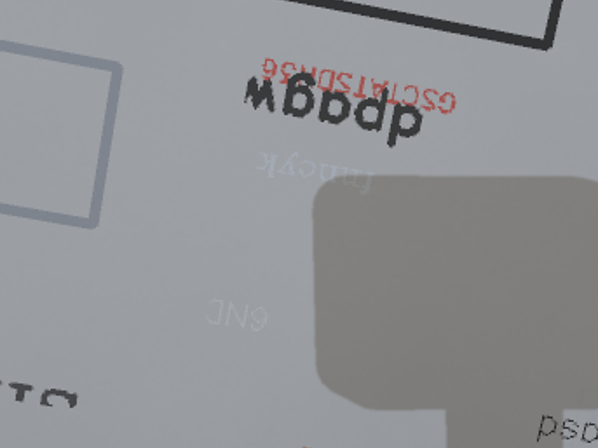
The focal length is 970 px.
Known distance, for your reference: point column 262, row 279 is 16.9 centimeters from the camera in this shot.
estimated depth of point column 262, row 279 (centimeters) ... 16.9
